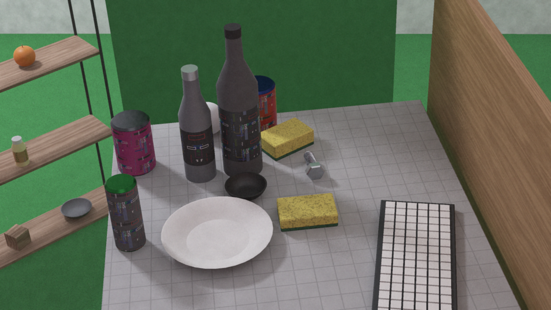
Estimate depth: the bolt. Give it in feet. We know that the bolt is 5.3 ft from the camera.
5.3 ft.

